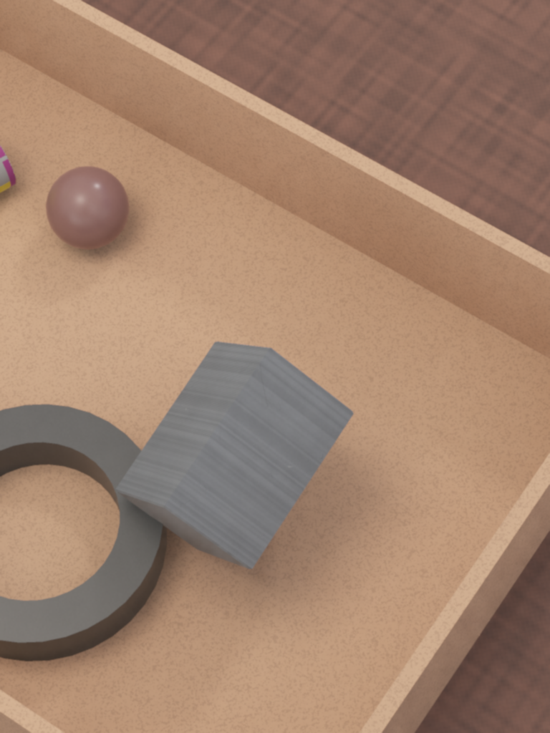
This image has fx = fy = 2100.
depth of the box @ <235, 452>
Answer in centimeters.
The depth of the box @ <235, 452> is 87.1 centimeters.
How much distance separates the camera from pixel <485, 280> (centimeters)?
The range from the camera to pixel <485, 280> is 95.9 centimeters.
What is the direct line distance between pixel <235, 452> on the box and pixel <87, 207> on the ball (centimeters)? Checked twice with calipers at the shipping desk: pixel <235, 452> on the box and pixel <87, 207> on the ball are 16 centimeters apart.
The straight-line distance between pixel <235, 452> on the box and pixel <87, 207> on the ball is 16 centimeters.
